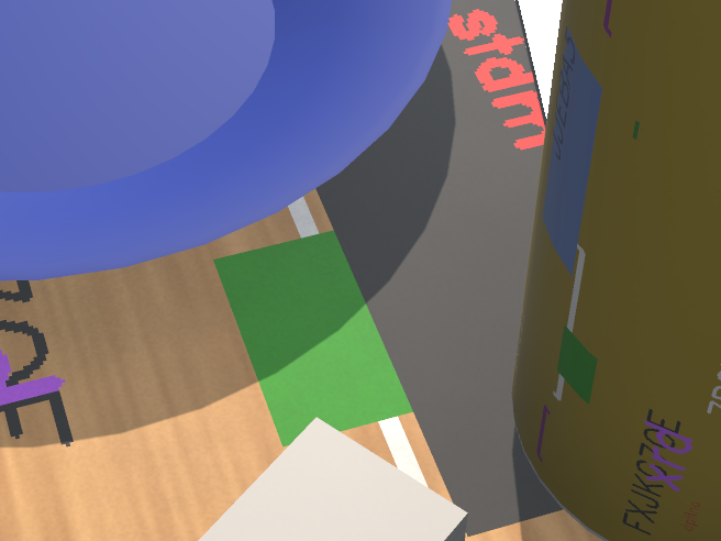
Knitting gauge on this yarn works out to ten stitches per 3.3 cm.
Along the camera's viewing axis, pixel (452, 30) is 35.8 cm out.
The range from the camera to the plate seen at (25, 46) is 34.7 cm.
